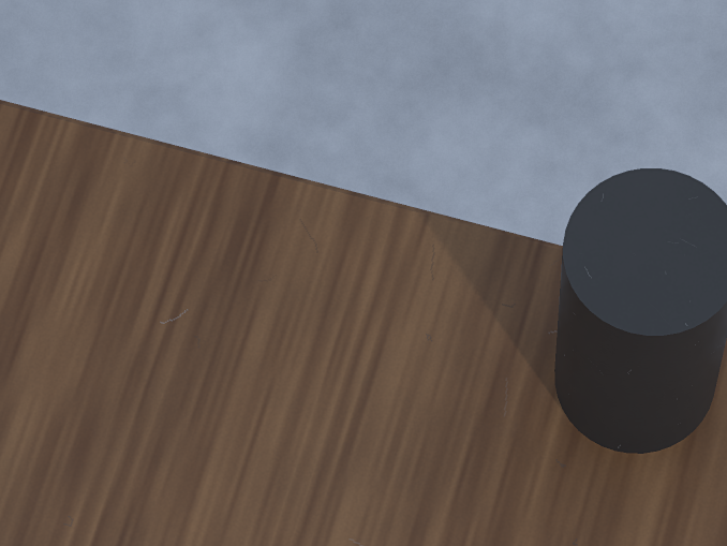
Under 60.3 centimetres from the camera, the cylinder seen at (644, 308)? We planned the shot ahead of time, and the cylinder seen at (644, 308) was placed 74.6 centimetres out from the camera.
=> No.
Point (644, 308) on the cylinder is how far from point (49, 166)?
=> 20.6 centimetres.
